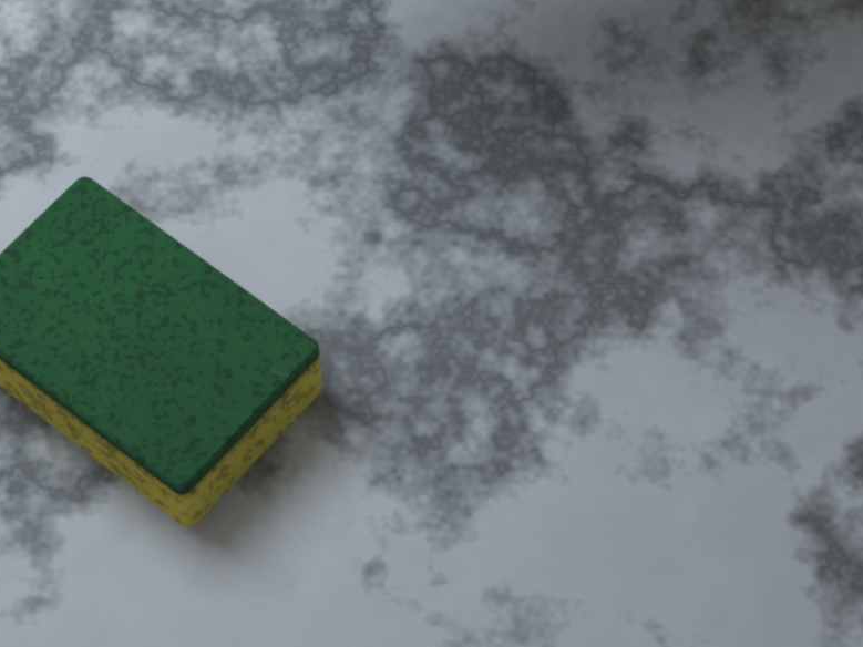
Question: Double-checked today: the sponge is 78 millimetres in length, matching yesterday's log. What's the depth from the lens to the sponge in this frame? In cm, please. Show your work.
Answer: True size = 7.8 cm (given)
Edge pixels: (6, 247), (268, 447)
Apparent size = √((268 − 6)² + (447 − 247)²) = 330 px
Focal length ≈ 2680 px
Depth = focal length × true size / apparent size = 2680 × 7.8 / 330 = 63.3 cm
